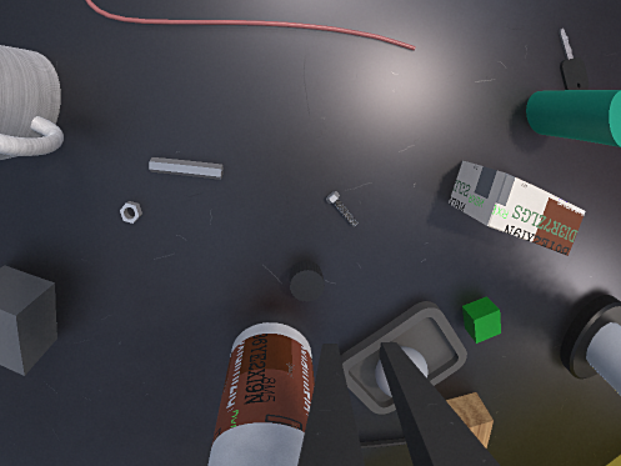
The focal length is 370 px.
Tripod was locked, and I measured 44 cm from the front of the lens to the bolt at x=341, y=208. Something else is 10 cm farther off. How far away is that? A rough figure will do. That would be 54 cm.
